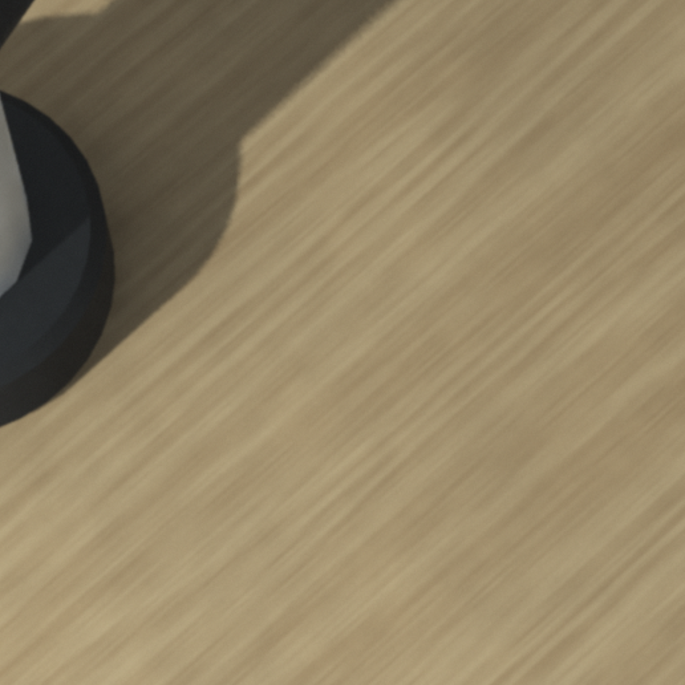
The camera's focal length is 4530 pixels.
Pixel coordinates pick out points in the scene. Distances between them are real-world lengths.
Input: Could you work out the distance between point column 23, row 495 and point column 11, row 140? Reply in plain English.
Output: That's roughly 0.1 m.
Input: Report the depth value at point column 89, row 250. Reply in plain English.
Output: I'd estimate 1.24 m.
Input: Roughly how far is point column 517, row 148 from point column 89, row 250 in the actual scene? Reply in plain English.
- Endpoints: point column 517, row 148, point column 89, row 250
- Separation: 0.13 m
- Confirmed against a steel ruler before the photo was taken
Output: 0.13 m
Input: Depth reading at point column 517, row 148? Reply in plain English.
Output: 1.28 m from the camera.
